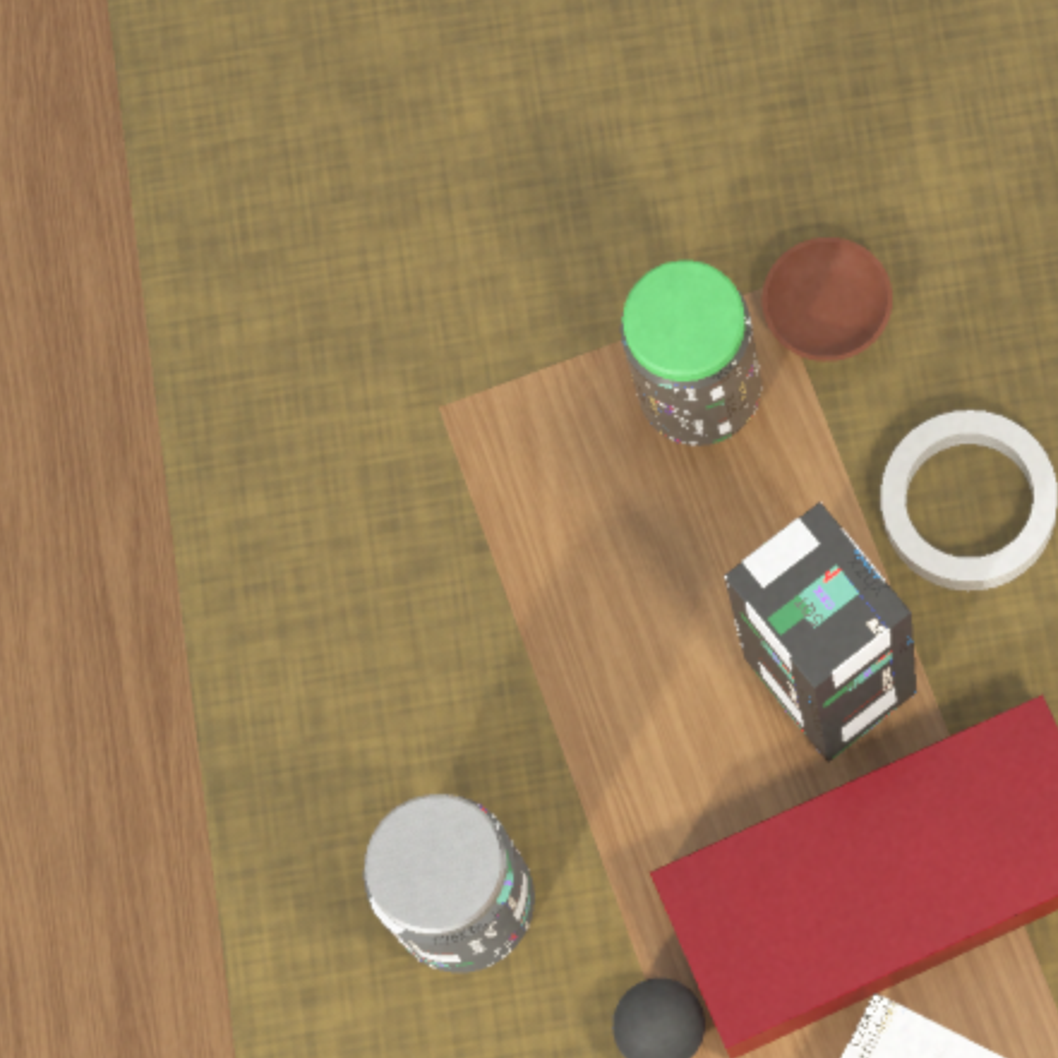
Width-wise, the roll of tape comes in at 0.1 m.
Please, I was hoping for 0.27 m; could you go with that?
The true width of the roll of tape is 0.1 m.
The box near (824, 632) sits 2.14 m from the camera.
